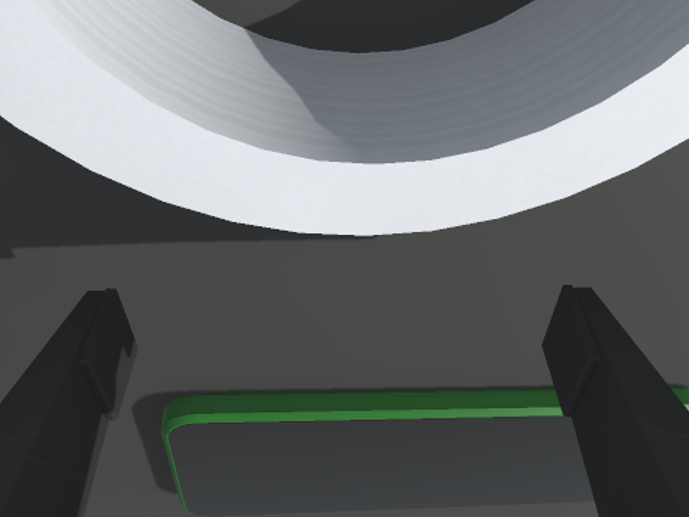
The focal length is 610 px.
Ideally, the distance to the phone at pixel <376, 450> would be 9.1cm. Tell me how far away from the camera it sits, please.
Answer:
Approximately 17.6cm.
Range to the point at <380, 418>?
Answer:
Approximately 16.1cm.
